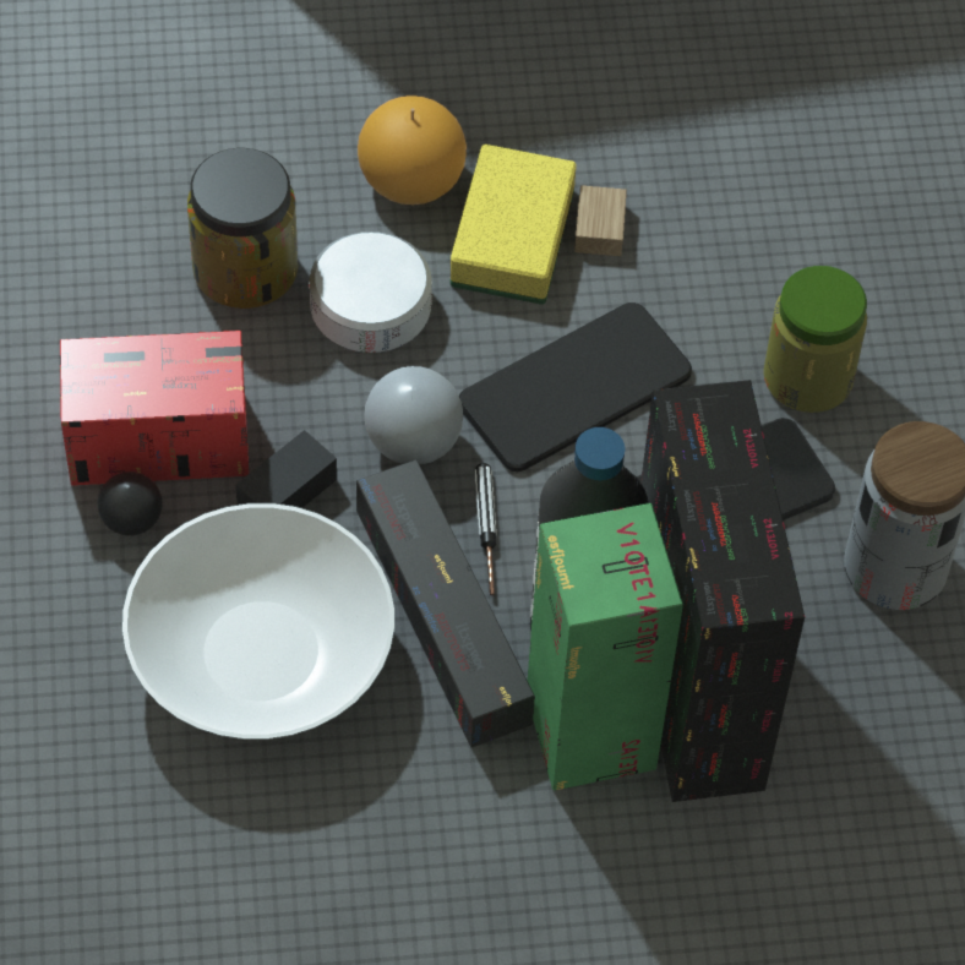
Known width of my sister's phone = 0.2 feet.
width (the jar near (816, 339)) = 0.2 feet
